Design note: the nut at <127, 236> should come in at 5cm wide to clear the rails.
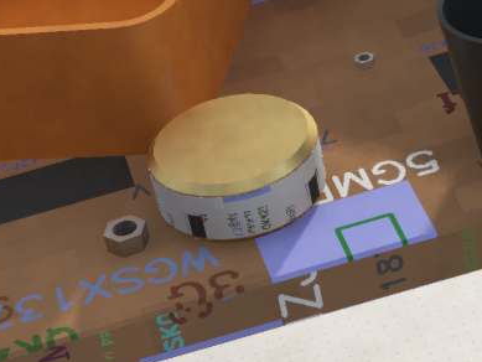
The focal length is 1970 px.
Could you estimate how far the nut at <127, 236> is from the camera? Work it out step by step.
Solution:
True size ~ 2.1 cm
Endpoints: (105, 243), (146, 229)
Size in pixels = sqrt((146 - 105)**2 + (243 - 229)**2) = 43 px
Distance = focal length * true size / size in pixels = 1970 * 2.1 / 43 = 96.2 cm
